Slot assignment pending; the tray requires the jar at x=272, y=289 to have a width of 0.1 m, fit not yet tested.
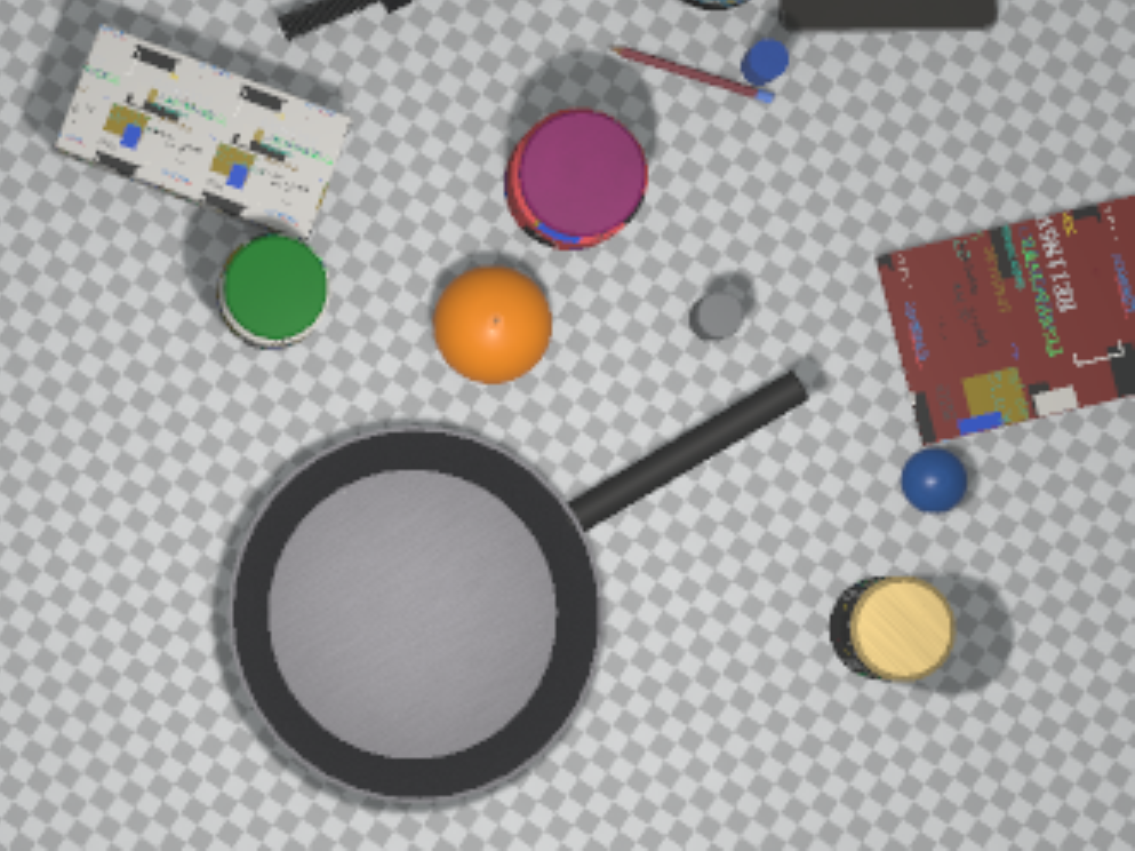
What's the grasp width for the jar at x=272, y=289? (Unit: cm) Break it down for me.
Distance ≈ 393.2 cm
Edges: (232, 331), (314, 249)
Size in the image = √((314 - 232)² + (331 - 249)²) = 116 px
Focal length ≈ 6220 px
True size = distance · size in the image / focal length = 393.2 · 116 / 6220 = 7.3 cm
